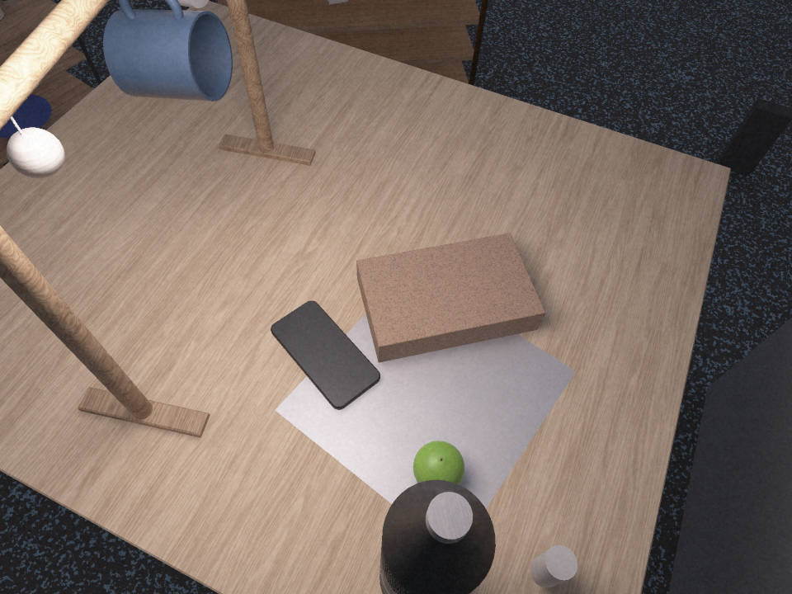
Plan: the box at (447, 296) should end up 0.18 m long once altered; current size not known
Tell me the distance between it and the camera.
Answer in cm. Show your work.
Real size ≈ 23.3 cm
Edges: (365, 311), (529, 277)
Size in the image = √((529 - 365)² + (311 - 277)²) = 167 px
Focal length ≈ 580 px
Depth = focal length · real size / size in the image = 580 · 23.3 / 167 = 80.9 cm
